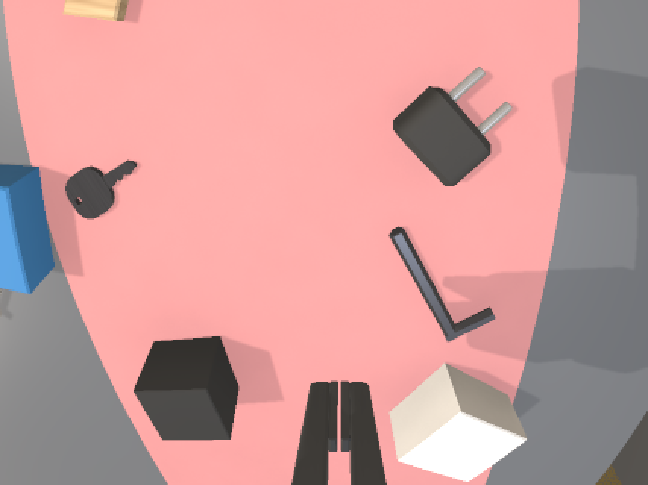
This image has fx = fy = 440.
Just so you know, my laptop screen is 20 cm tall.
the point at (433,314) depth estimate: 22 cm
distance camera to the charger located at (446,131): 16 cm
